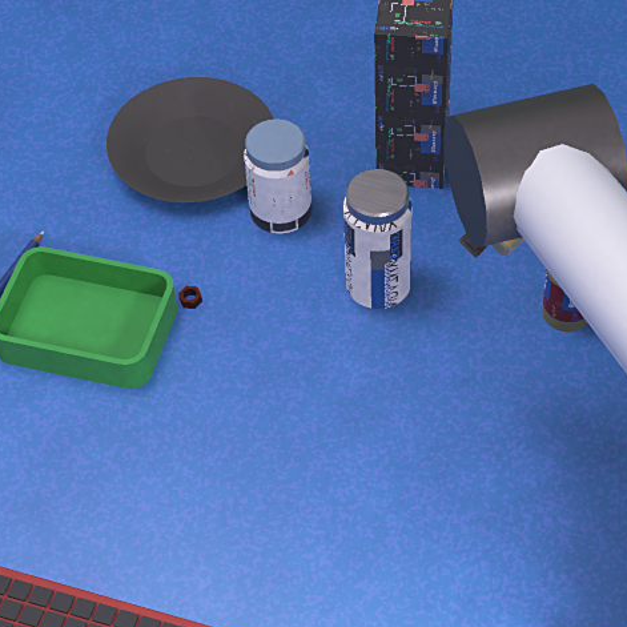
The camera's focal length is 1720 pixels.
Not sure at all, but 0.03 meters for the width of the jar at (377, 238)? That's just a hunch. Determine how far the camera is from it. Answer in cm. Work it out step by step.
Physical size ≈ 5.9 cm
Endpoints: (345, 238), (410, 238)
Size in the image = 410 − 345 = 65 px
Distance = focal length × physical size / size in the image = 1720 × 5.9 / 65 = 156.1 cm
